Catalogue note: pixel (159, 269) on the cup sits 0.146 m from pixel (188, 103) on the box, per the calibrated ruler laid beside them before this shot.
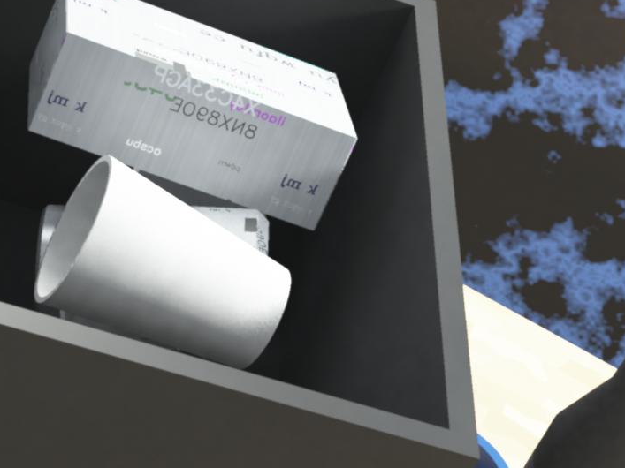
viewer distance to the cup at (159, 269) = 1.227 m
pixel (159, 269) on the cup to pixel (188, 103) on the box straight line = 0.146 m
